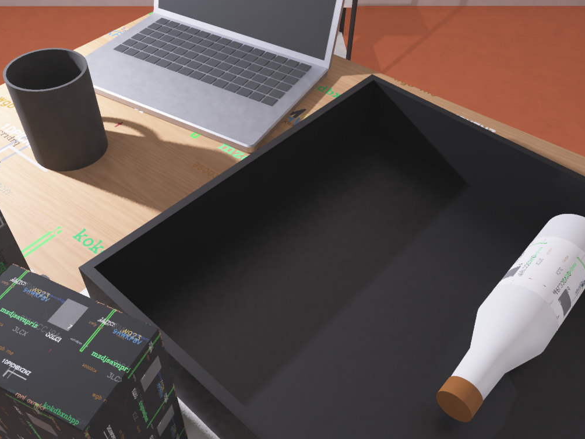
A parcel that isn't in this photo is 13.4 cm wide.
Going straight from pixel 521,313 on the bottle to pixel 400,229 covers 16.9 cm.
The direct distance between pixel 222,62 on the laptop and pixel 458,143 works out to 35.7 cm.
